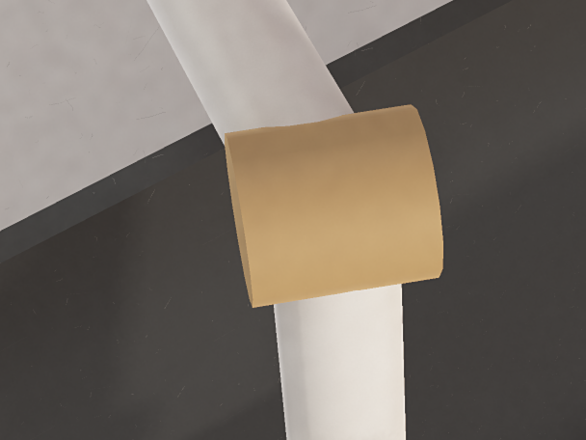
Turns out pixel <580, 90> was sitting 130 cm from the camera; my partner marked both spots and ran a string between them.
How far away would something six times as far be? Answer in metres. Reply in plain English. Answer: It works out to 7.8 meters.
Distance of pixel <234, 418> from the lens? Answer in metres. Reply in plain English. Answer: It's 1.43 meters away.
